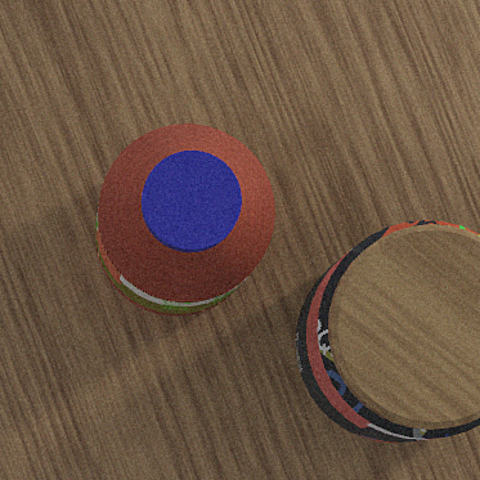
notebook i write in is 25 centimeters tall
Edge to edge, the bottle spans 6 centimeters.
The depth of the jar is 99 centimeters.
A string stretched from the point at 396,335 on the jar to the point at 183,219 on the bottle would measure 8 centimeters.
